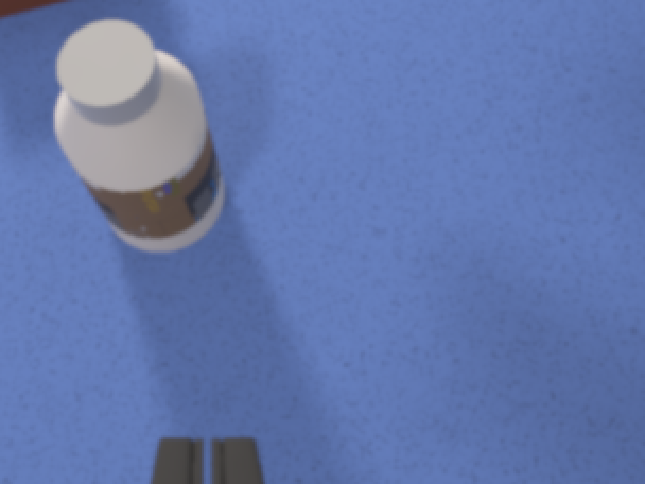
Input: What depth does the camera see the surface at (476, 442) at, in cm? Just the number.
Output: 31.8
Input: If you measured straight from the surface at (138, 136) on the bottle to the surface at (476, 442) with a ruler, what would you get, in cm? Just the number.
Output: 15.6
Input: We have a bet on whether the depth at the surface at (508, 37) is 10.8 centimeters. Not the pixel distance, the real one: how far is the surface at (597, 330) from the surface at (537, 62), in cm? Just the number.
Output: 11
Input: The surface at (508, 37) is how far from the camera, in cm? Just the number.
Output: 37.2
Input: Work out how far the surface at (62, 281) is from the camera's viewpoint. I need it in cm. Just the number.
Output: 33.7
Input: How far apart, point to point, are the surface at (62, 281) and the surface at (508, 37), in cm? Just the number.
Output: 20.8
